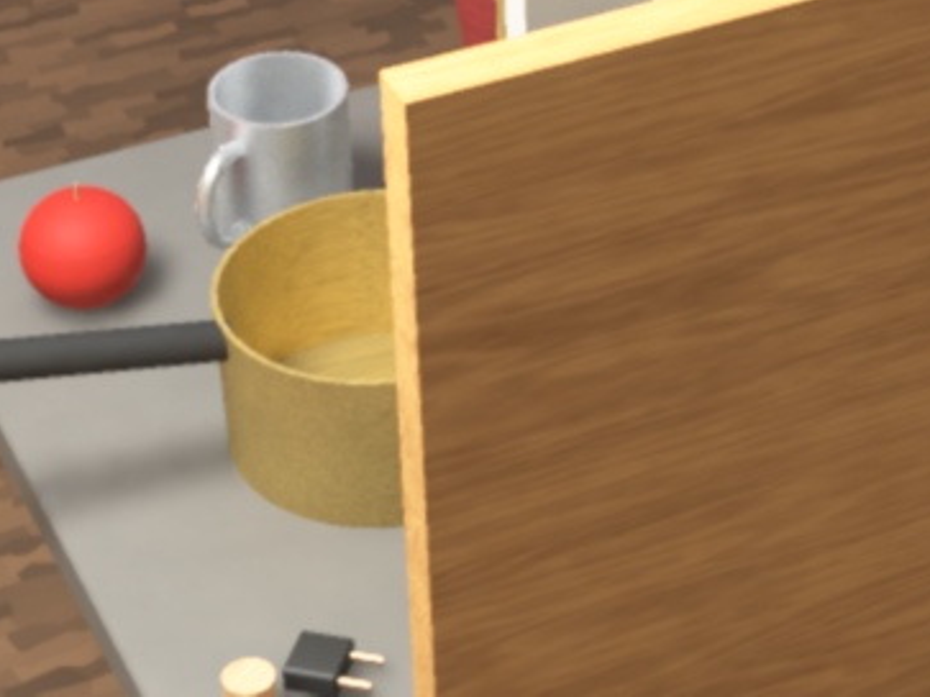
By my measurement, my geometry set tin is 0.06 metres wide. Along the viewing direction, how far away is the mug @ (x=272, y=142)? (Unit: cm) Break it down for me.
True span: about 7.7 cm
Opposite edges: (213, 149), (349, 149)
Apparent span = 349 - 213 = 136 px
Focal length: about 3700 px
Depth = focal length * true span / apparent span = 3700 * 7.7 / 136 = 209.5 cm
